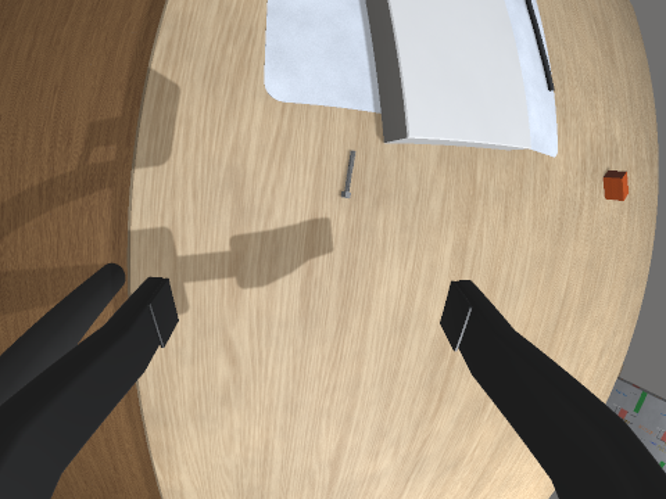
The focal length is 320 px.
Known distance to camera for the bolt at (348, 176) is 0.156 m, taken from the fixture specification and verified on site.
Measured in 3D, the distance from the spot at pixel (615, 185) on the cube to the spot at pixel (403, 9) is 0.353 m.
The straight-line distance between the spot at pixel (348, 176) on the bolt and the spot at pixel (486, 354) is 0.11 m.
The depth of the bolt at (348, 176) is 0.156 m.
